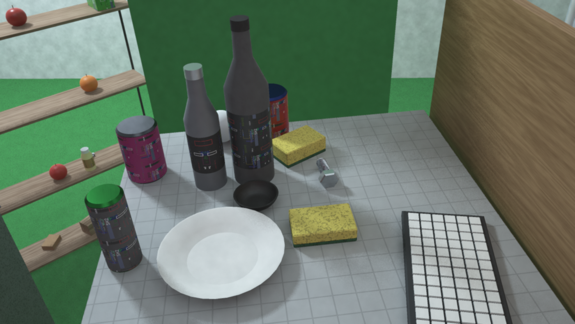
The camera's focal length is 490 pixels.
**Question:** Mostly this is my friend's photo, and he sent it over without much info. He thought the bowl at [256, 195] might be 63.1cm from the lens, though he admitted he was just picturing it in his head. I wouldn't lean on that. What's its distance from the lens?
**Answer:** 87cm.

